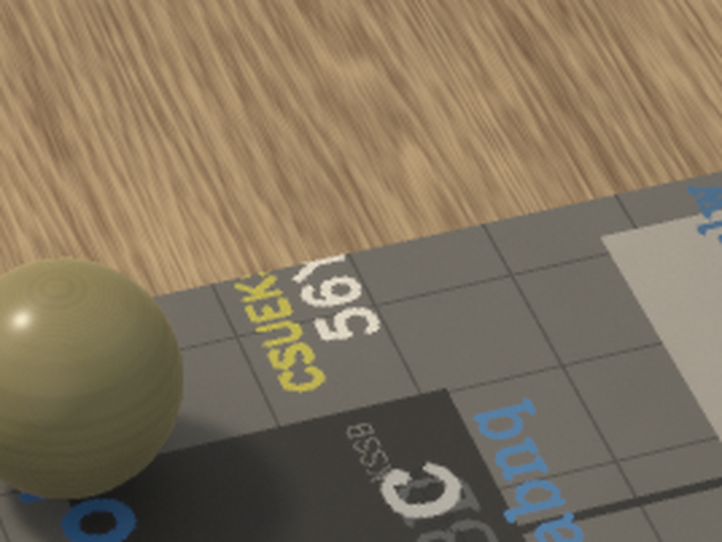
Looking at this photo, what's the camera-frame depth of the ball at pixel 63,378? about 0.698 meters
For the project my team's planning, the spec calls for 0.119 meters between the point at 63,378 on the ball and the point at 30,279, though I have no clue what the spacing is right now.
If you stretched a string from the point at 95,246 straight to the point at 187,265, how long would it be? about 0.046 meters
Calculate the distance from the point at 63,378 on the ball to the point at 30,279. about 0.021 meters
